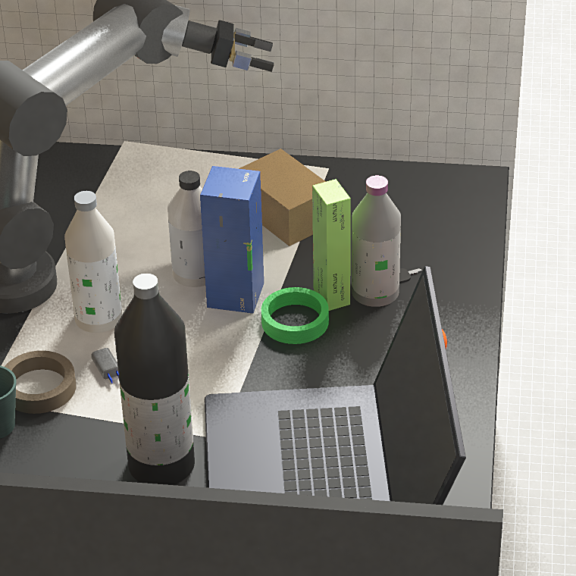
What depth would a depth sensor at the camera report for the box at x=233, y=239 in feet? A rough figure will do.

About 9 feet

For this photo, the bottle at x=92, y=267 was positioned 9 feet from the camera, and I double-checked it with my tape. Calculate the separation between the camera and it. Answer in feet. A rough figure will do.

9 feet

